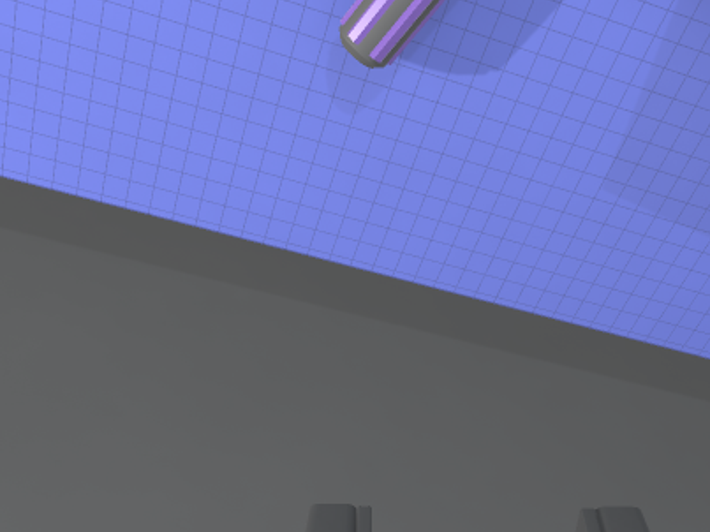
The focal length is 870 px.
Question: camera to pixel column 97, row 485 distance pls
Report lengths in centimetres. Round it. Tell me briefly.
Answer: Approximately 31 centimeters.

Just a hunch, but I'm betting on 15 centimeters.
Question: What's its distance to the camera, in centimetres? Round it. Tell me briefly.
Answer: Close to 31 centimeters.

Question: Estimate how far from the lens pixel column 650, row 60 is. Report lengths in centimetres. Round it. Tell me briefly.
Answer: Maybe 34 centimeters.

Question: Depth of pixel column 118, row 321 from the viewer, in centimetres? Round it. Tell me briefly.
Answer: Its depth is about 39 centimeters.

